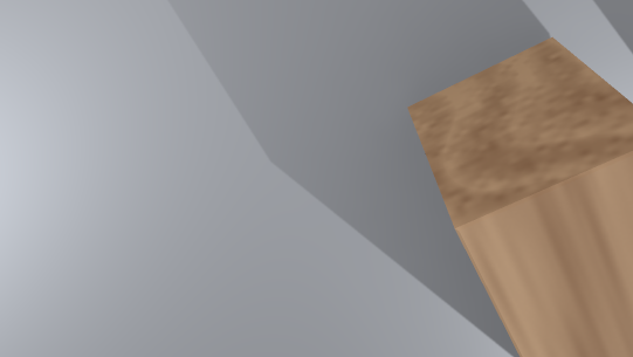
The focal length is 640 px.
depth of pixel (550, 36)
~0.155 m

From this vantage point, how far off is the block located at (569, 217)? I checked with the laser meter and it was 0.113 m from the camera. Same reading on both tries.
0.113 m

